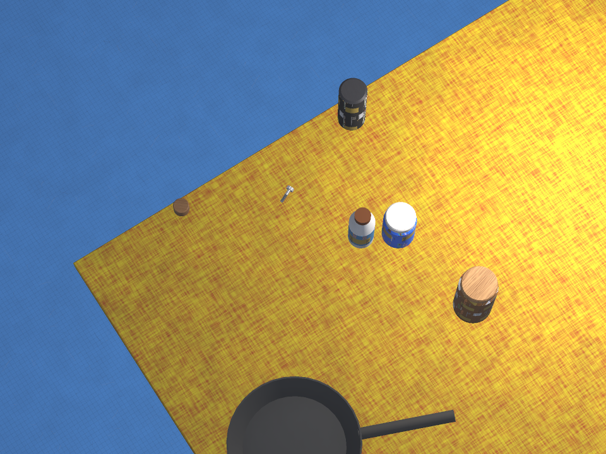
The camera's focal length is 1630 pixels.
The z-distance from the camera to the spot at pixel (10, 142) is 4.04 m.
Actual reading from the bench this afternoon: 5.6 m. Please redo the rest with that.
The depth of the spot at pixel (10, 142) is 5.6 m.
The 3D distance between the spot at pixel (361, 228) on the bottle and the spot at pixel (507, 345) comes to 0.48 m.
